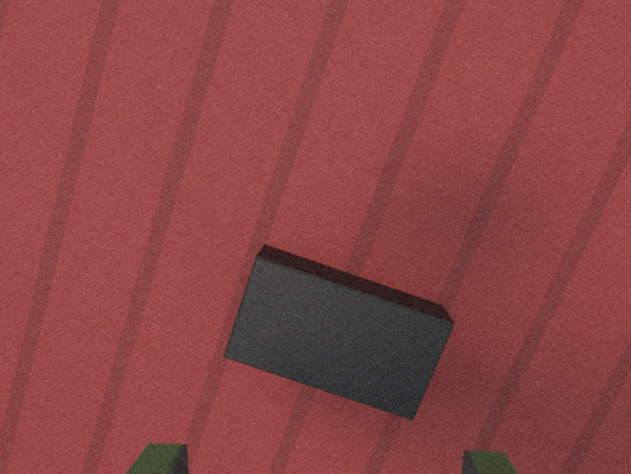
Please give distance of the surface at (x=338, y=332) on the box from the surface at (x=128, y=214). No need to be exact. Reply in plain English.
Going straight from the surface at (x=338, y=332) on the box to the surface at (x=128, y=214) covers 10 centimetres.
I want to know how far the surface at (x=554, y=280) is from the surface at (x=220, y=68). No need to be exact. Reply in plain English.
The 3D distance between the surface at (x=554, y=280) and the surface at (x=220, y=68) comes to 16 centimetres.
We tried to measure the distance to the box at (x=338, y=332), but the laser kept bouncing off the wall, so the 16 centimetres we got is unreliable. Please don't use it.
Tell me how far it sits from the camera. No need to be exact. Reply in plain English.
The distance from the camera to the box at (x=338, y=332) is 17 centimetres.
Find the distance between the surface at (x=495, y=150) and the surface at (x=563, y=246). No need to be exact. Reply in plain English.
As the crow flies, the surface at (x=495, y=150) to the surface at (x=563, y=246) is 5 centimetres.
